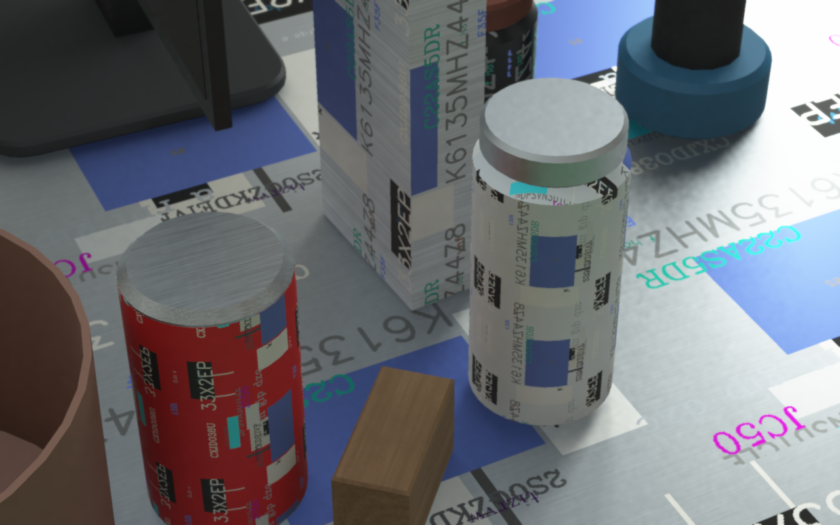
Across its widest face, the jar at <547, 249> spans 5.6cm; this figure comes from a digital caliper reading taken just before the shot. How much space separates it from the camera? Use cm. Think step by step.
Actual span = 5.6 cm (from the question)
Opposite edges: (470, 247), (623, 256)
Apparent span = √((623 - 470)² + (256 - 247)²) = 153 px
Focal length ≈ 1740 px
Depth = focal length · actual span / apparent span = 1740 · 5.6 / 153 = 63.7 cm
